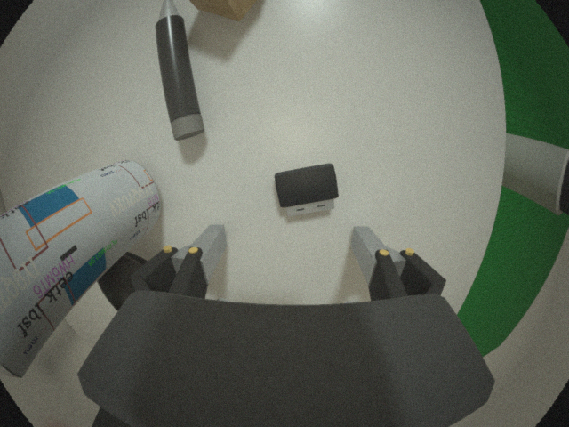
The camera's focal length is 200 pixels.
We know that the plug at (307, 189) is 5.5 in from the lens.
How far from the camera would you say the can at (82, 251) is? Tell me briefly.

The depth is 2.8 in.

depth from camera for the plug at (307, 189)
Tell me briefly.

5.5 in from the camera.

